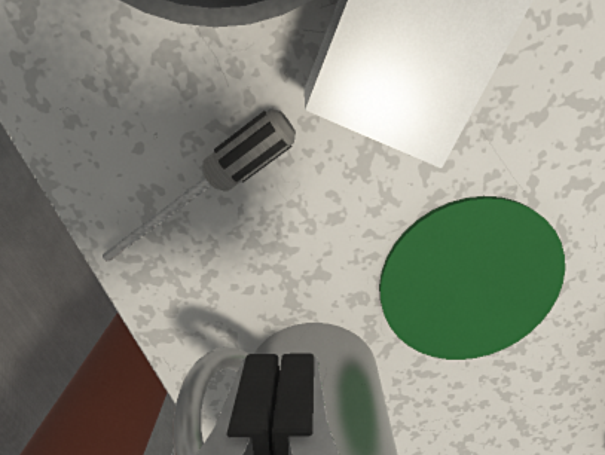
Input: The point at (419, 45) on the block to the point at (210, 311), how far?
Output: 16.5 cm
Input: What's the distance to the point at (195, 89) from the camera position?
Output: 18.3 cm
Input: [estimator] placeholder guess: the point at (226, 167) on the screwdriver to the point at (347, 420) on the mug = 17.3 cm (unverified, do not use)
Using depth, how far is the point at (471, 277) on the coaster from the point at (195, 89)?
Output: 16 cm
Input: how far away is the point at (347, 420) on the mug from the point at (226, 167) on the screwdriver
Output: 11.5 cm
